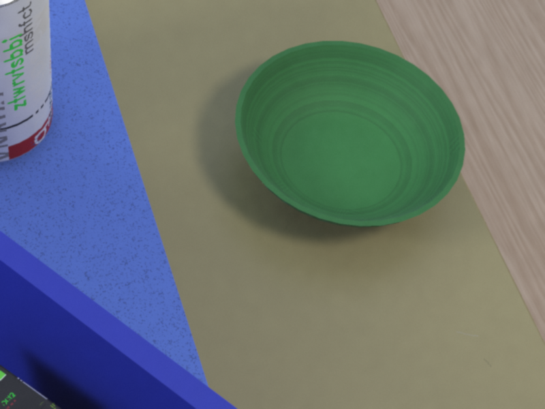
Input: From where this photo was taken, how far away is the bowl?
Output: ~62.8 centimetres
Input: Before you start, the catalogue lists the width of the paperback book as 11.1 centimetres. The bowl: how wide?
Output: ~12.3 centimetres
